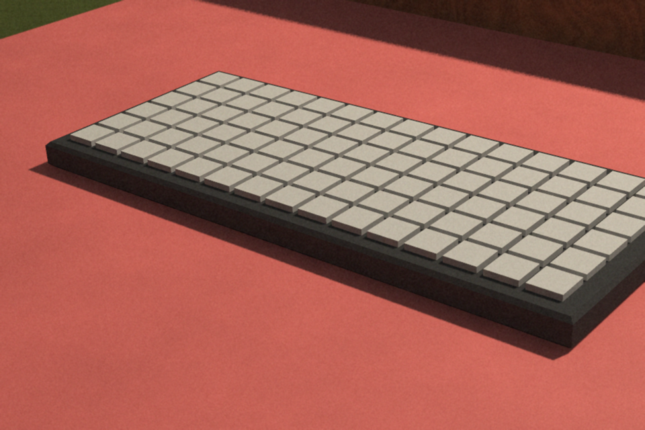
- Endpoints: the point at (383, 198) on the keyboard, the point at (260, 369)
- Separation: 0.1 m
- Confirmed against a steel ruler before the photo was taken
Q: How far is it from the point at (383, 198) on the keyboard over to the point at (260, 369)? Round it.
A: 0.1 m
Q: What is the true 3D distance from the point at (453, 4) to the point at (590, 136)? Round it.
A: 0.18 m
